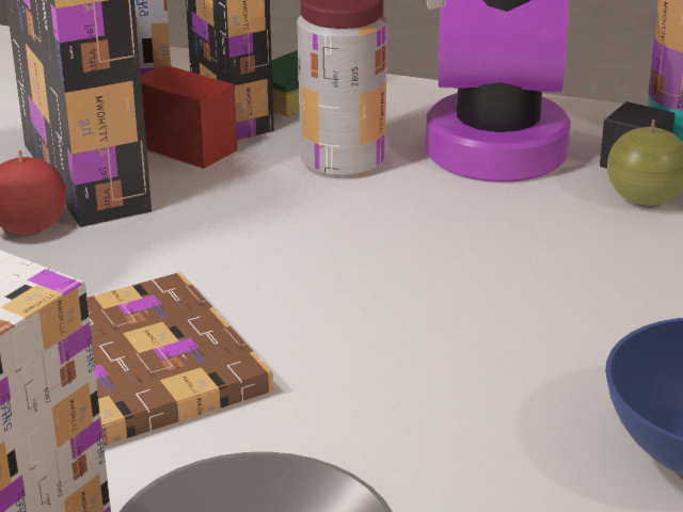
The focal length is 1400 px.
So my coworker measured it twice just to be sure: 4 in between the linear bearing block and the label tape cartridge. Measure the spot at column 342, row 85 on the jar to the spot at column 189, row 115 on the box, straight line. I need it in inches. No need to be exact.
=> 5 in
